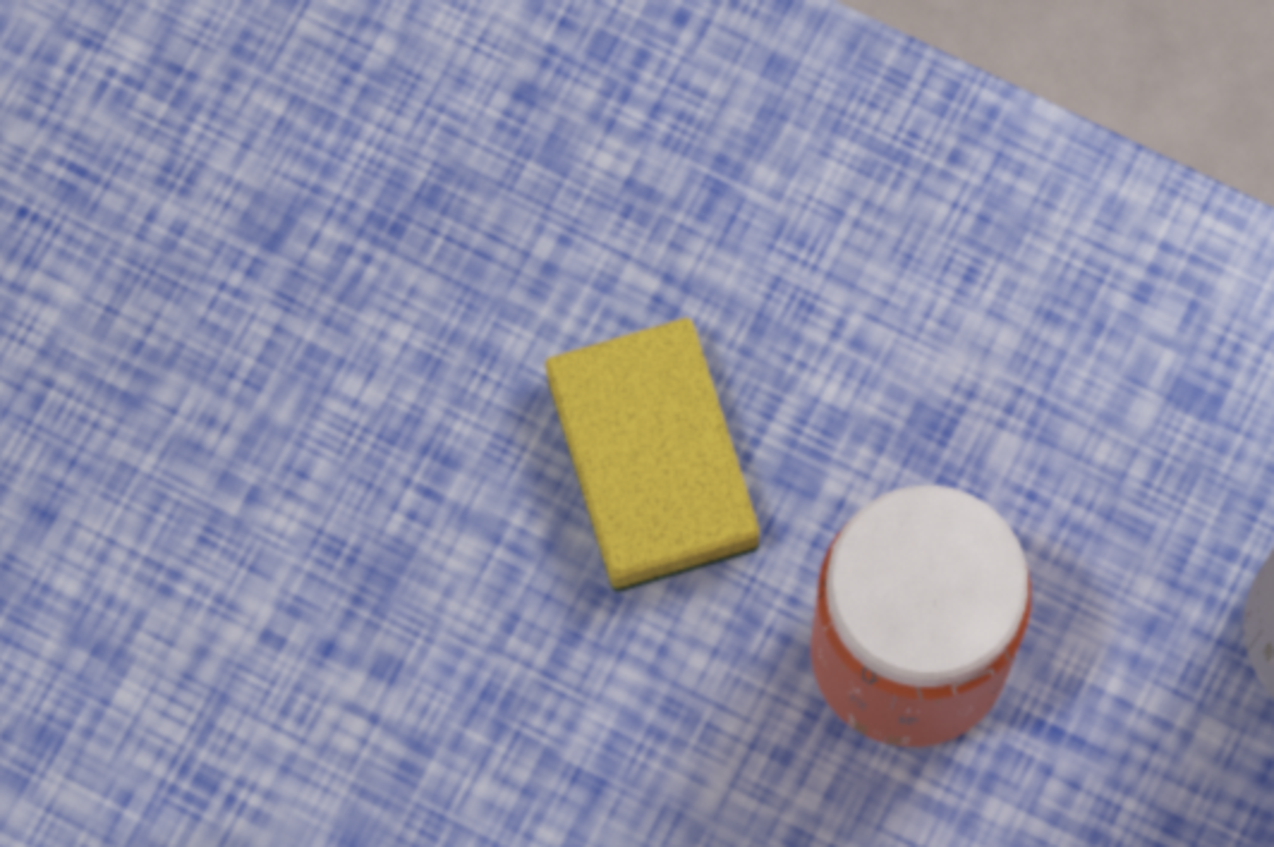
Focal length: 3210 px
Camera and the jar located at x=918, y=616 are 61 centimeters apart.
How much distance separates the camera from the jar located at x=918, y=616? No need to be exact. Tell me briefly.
Depth: 61 centimeters.

